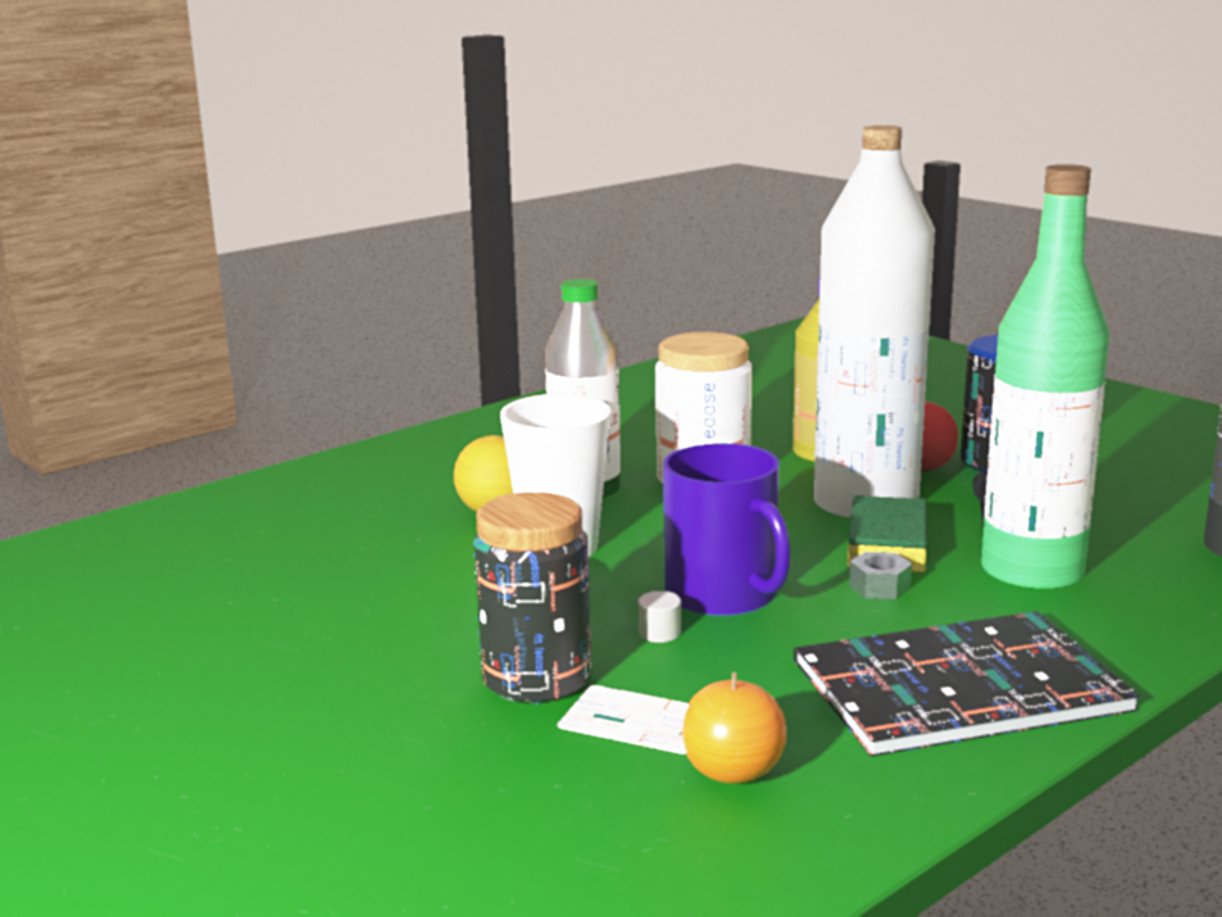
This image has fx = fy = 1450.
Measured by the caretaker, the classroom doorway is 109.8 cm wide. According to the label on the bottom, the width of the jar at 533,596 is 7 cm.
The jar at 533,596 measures 7 cm across.
